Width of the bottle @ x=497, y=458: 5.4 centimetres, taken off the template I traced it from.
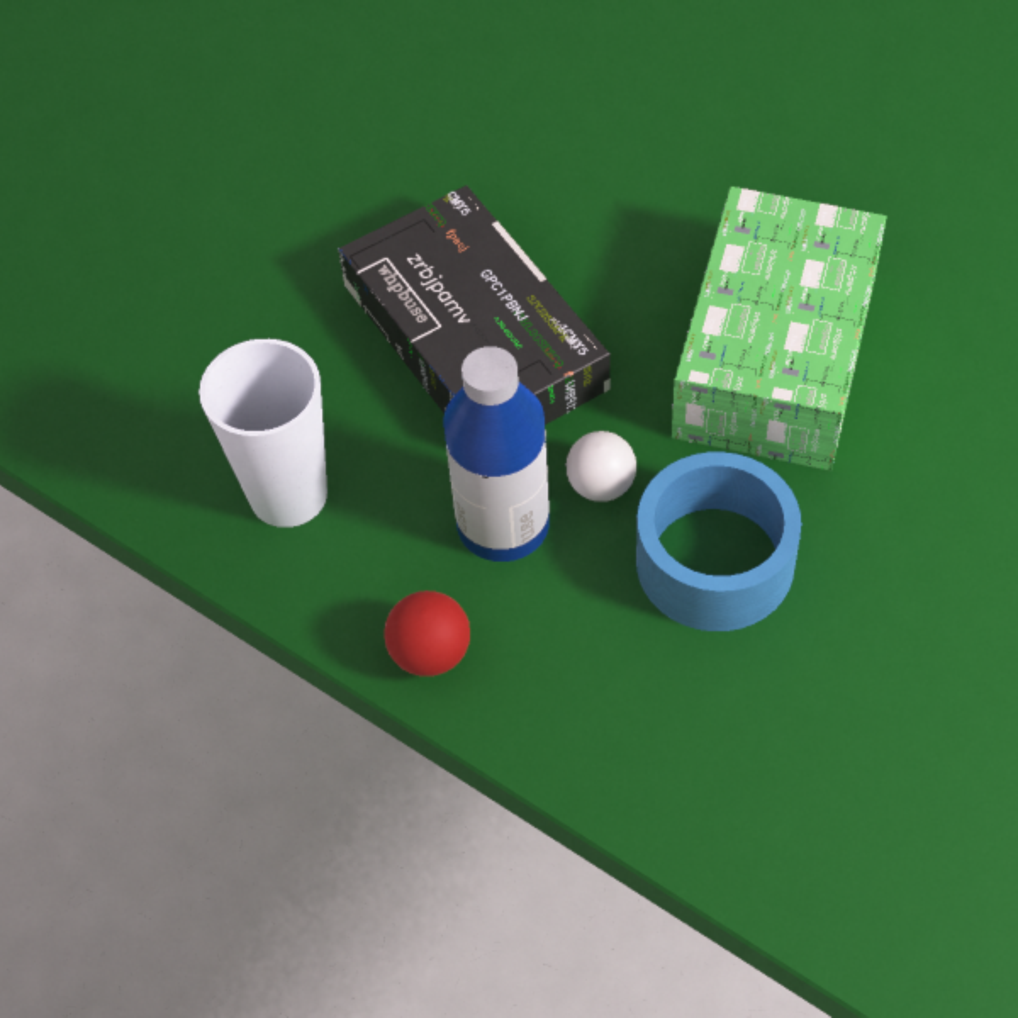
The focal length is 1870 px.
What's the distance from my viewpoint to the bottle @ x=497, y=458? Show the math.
Real size = 5.4 cm (given)
Edges: (448, 457), (544, 450)
Size in pixels = √((544 − 448)² + (457 − 450)²) = 96 px
Distance from the camera = focal length × real size ÷ size in pixels = 1870 × 5.4 ÷ 96 = 105.2 cm
